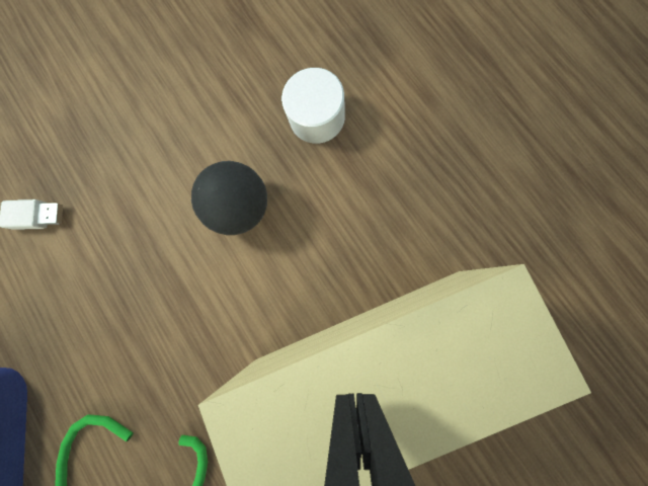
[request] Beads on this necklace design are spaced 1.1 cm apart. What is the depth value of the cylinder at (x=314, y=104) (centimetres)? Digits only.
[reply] 18.3
